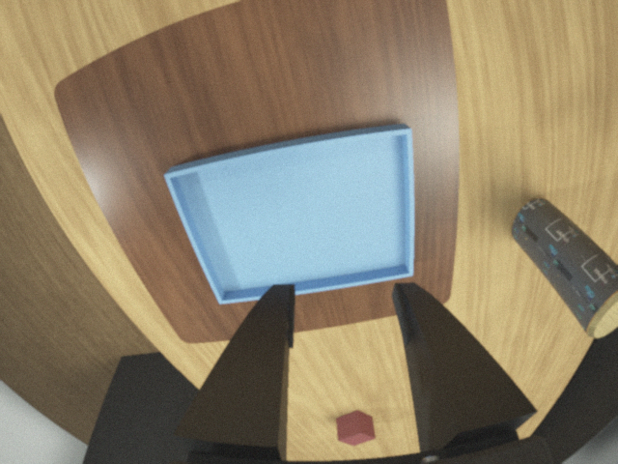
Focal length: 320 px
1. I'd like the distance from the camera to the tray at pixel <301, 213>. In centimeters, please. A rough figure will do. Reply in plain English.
25 cm, roughly.
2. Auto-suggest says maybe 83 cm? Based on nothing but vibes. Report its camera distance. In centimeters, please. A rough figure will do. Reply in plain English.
The camera is 25 cm from the tray at pixel <301, 213>.
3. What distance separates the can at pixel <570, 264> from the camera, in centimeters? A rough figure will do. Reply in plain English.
That's 18 cm.
